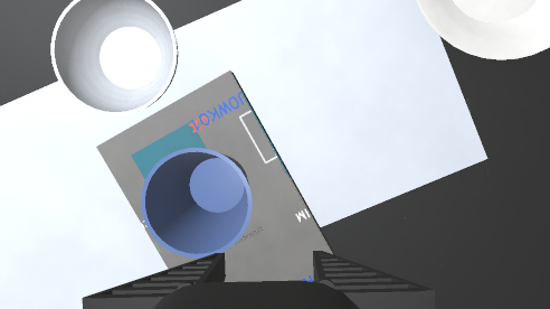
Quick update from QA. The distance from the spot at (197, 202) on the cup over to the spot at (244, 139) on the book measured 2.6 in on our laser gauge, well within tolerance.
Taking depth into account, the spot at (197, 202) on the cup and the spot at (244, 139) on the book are 2.6 in apart.
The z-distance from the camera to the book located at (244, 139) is 13.5 in.
